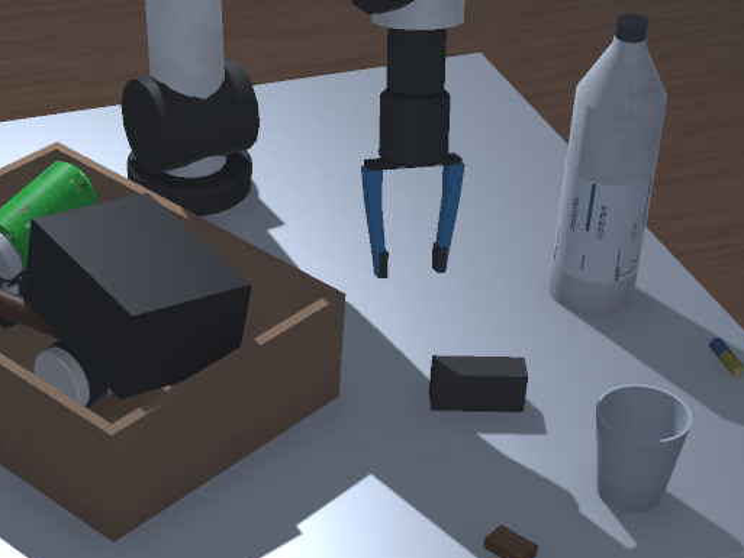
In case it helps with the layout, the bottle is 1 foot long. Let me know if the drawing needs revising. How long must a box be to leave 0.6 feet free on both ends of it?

It works out to 2.2 feet.

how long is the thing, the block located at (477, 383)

It's 0.3 feet long.

